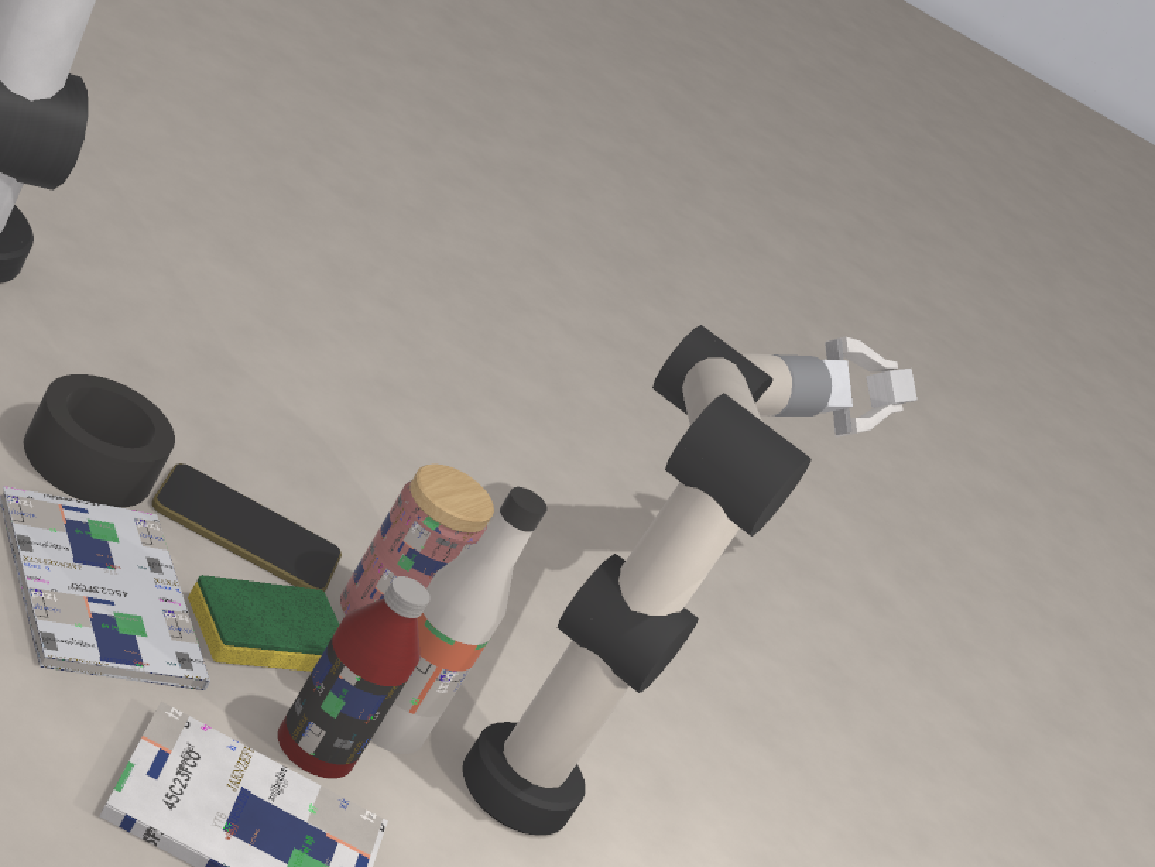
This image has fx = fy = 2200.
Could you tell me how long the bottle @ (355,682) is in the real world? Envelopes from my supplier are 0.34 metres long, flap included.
About 0.16 metres.
